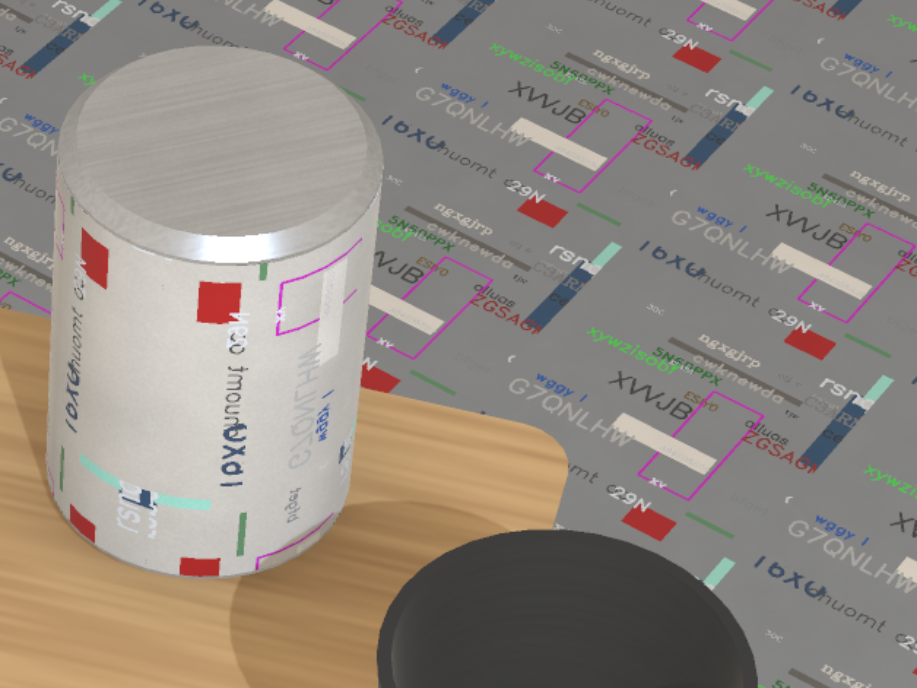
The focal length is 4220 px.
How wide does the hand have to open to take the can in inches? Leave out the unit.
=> 2.8
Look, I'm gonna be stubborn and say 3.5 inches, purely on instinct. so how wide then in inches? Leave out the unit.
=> 2.8
